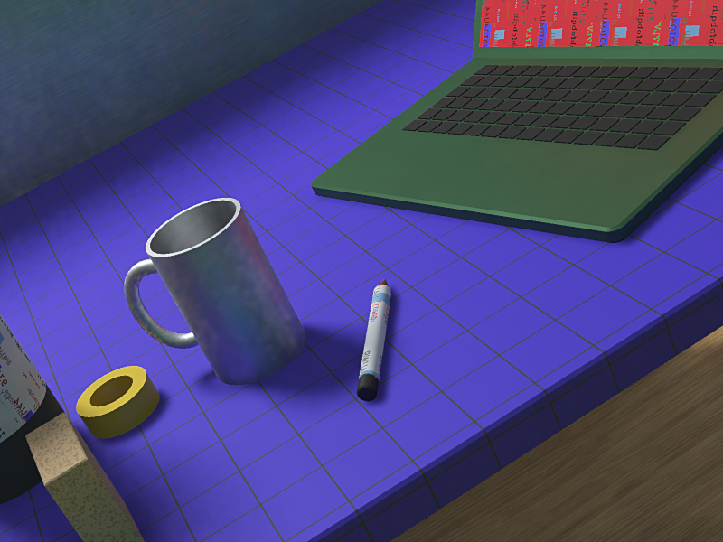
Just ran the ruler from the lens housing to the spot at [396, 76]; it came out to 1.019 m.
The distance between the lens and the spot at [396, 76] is 1.019 m.
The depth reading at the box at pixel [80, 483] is 0.543 m.
